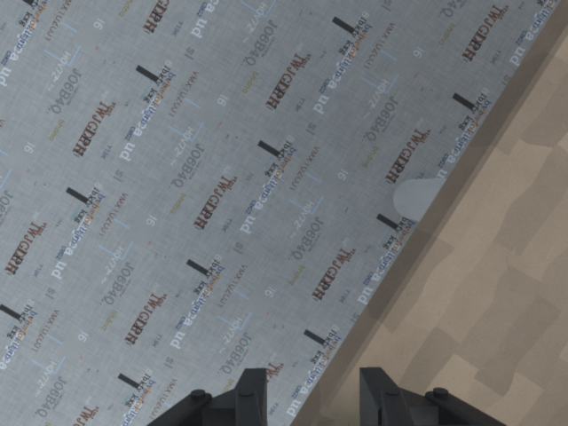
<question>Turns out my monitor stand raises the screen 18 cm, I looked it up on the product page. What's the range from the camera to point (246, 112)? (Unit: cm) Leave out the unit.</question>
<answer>91.6</answer>
